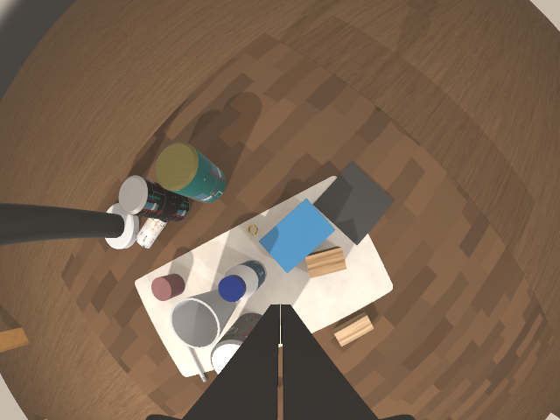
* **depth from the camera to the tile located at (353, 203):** 14.8 inches
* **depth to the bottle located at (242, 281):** 10.4 inches
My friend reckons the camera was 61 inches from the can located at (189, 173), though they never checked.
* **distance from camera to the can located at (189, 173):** 11.1 inches
